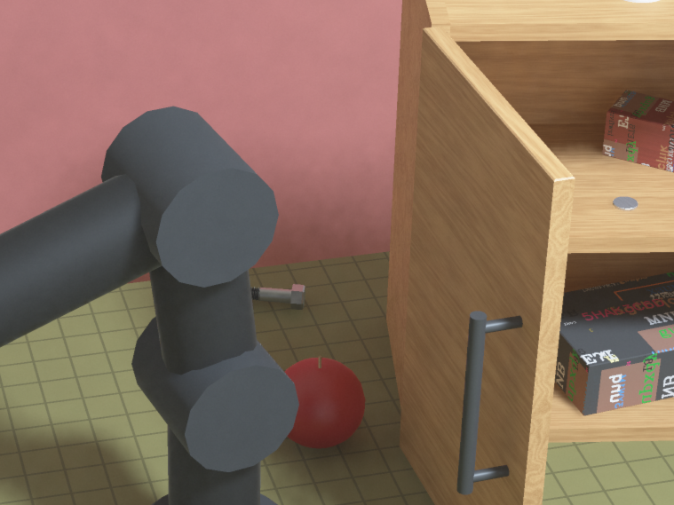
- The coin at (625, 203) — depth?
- 5.3 feet.
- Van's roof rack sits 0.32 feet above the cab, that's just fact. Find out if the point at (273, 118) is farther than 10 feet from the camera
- No.
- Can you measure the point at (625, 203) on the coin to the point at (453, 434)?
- 0.8 feet.
